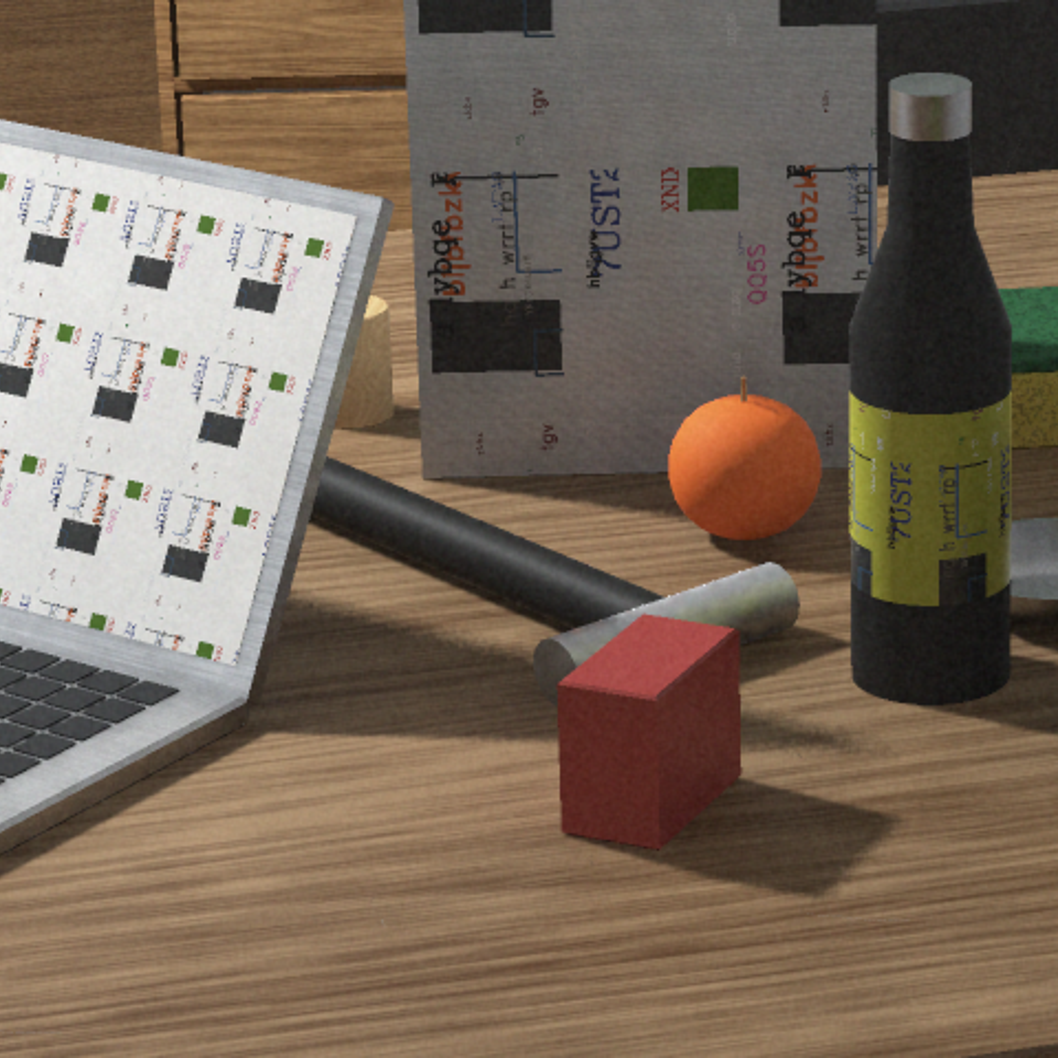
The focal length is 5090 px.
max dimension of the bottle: 0.24 m
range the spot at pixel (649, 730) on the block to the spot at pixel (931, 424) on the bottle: 0.17 m
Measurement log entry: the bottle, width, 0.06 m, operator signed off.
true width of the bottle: 0.06 m
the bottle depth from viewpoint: 1.89 m
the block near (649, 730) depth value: 1.79 m
